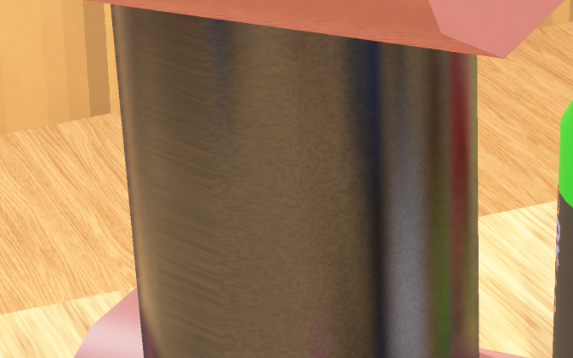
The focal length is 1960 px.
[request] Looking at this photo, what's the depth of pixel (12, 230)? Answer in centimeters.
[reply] 262.5 cm
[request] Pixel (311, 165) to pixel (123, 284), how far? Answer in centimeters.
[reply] 215.5 cm
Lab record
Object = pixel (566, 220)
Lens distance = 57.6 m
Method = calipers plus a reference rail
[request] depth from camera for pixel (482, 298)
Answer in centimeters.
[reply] 77.1 cm
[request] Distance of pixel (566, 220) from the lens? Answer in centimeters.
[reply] 57.6 m can't be right. It looks like about 57.6 cm.
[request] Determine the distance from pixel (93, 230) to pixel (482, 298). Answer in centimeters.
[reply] 188 cm
